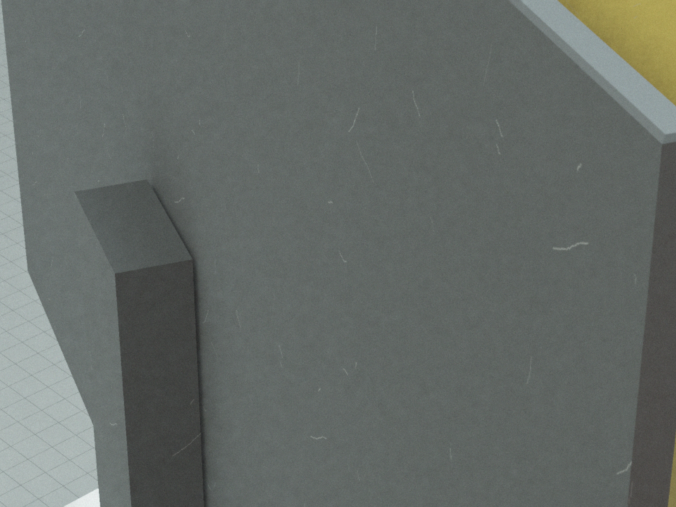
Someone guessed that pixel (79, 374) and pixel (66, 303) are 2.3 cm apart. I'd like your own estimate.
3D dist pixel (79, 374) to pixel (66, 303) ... 3.3 cm
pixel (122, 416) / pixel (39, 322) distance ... 200.7 cm
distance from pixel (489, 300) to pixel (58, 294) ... 54.7 cm
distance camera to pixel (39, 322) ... 261.7 cm
